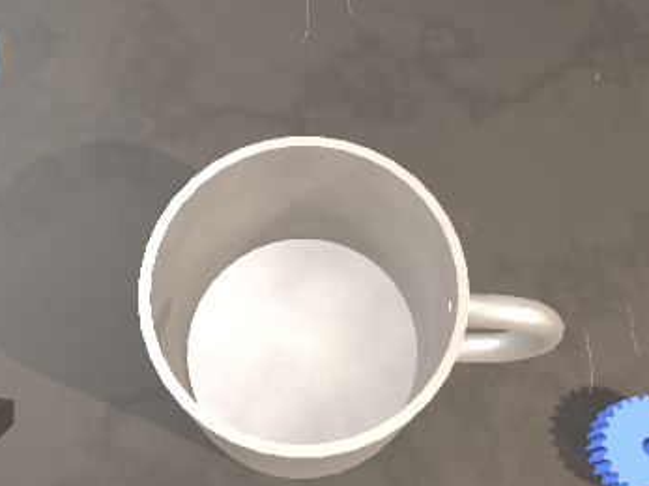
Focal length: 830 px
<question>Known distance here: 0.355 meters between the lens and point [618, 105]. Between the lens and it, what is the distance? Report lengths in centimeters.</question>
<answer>35.5 cm.</answer>
